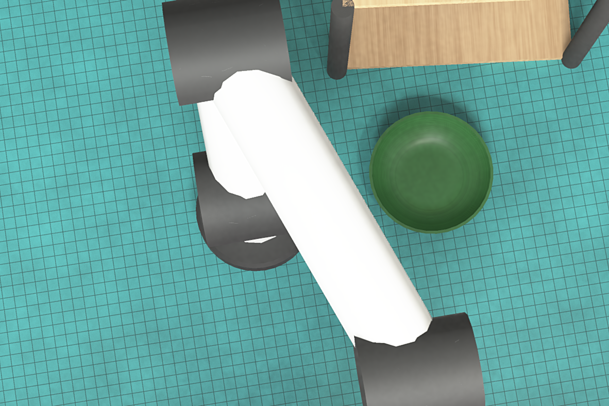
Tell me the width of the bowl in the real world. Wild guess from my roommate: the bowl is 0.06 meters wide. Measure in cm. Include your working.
Depth ≈ 175.6 cm
Edges: (369, 172), (492, 172)
Span in the image = 492 − 369 = 123 px
Focal length ≈ 1700 px
Physical span = depth × span in the image / focal length = 175.6 × 123 / 1700 = 12.7 cm
